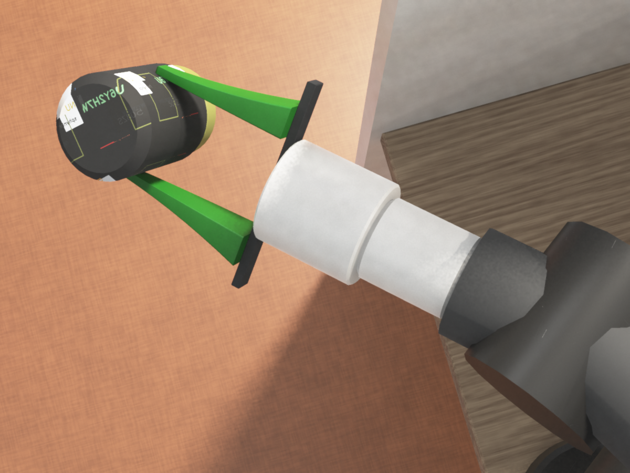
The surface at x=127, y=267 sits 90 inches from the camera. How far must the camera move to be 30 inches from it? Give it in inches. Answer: 60 inches
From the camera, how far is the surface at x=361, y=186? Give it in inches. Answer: 33.9 inches
